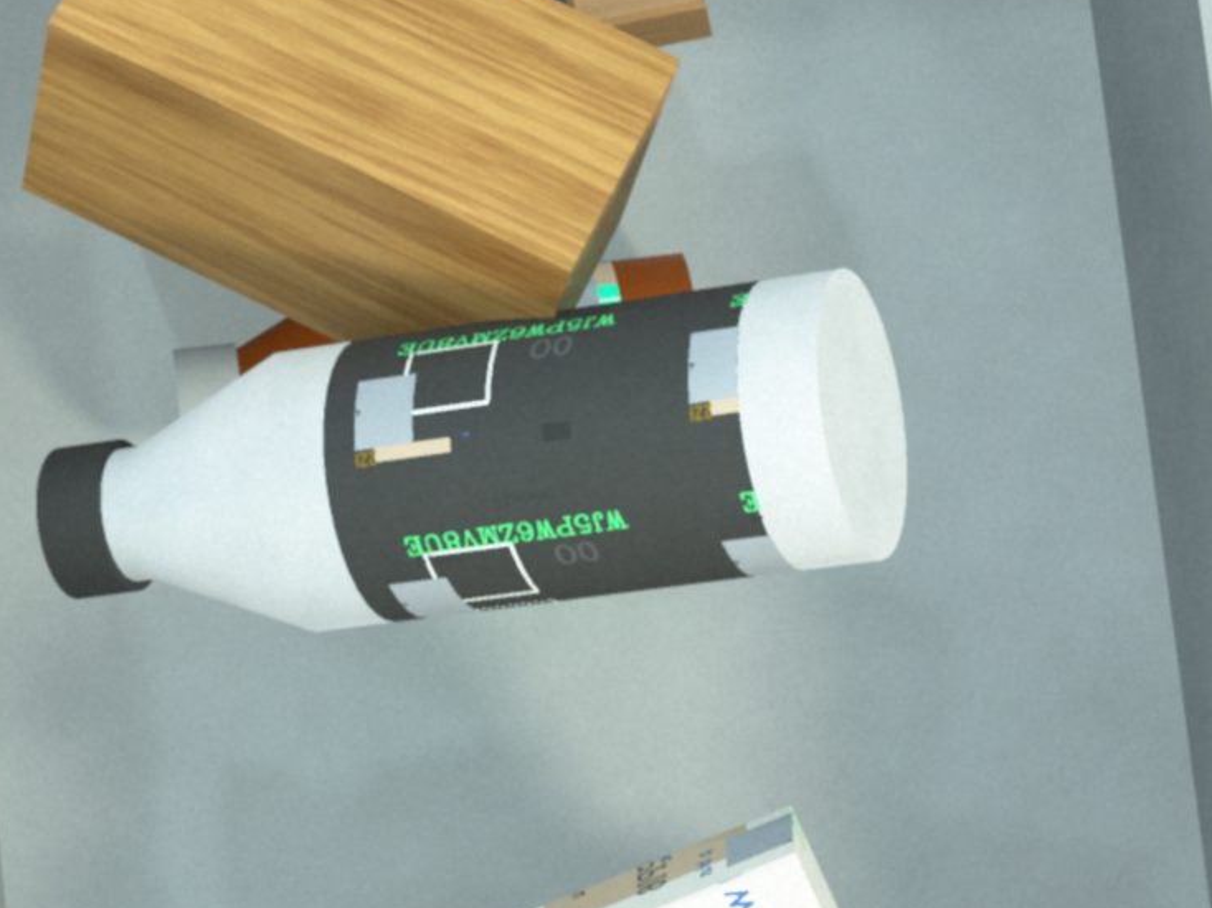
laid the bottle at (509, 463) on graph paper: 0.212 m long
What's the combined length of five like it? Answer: 1.06 m
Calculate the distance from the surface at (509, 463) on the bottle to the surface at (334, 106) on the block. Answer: 0.094 m
